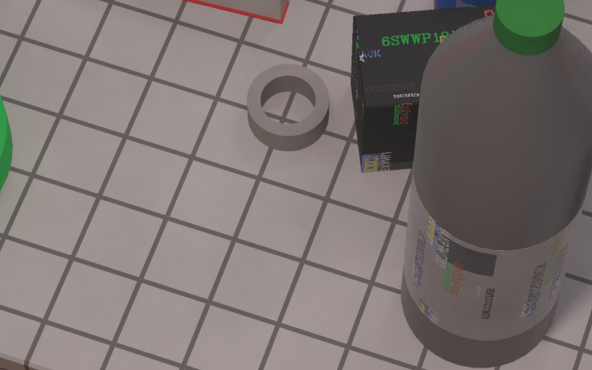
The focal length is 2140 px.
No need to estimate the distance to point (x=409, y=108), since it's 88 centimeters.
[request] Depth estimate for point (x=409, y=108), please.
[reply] The camera is 88 centimeters from point (x=409, y=108).
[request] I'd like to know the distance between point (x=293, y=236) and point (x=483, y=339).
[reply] I get 10.3 centimeters.
